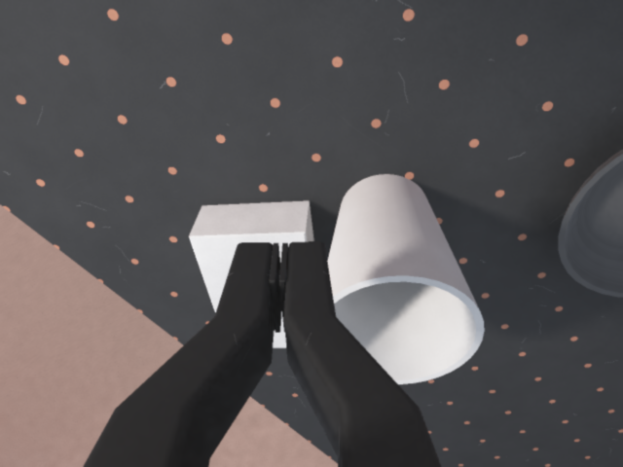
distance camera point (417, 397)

About 361 mm

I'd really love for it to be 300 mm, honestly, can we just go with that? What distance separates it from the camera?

About 361 mm

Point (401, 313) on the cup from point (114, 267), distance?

About 184 mm

